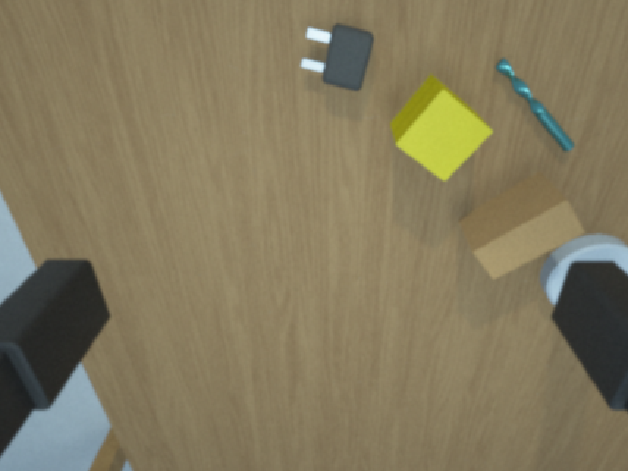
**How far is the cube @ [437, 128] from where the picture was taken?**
306 mm.

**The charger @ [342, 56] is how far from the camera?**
315 mm.

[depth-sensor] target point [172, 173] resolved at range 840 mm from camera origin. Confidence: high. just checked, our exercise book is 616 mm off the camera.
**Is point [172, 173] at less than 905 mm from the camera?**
Yes.

